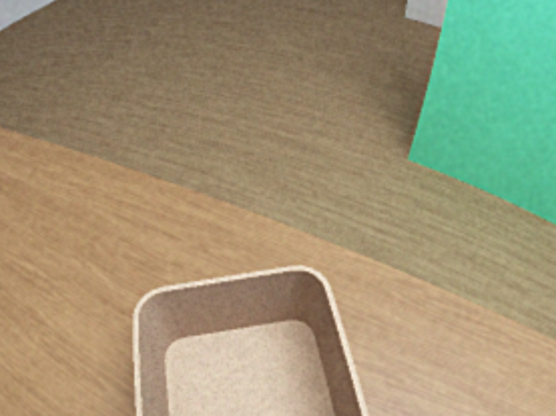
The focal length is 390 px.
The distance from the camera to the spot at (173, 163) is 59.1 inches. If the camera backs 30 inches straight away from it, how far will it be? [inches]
89.1 inches
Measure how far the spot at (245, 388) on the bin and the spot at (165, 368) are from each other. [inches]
2.9 inches
